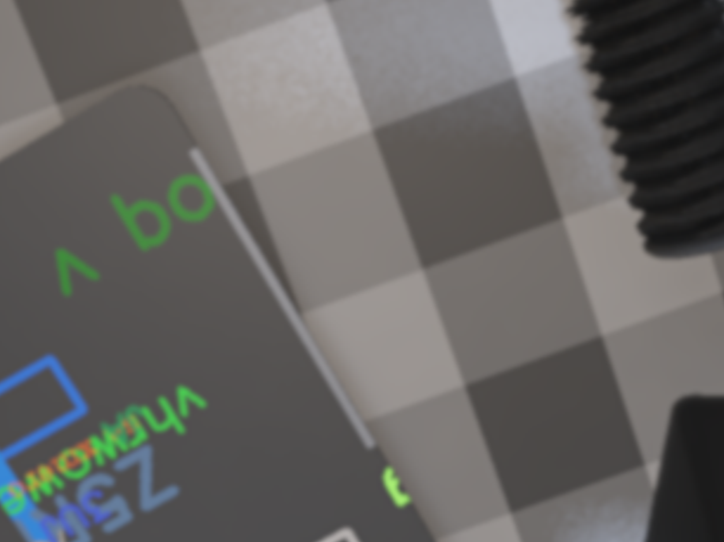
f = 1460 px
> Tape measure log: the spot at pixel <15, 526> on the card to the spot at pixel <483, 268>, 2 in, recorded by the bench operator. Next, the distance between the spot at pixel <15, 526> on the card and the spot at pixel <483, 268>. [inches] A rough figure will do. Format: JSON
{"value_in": 2}
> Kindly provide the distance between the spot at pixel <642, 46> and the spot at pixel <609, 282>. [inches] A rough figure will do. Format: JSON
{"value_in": 1}
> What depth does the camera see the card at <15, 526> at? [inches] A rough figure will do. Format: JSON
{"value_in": 5}
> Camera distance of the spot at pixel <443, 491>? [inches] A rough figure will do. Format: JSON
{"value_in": 6}
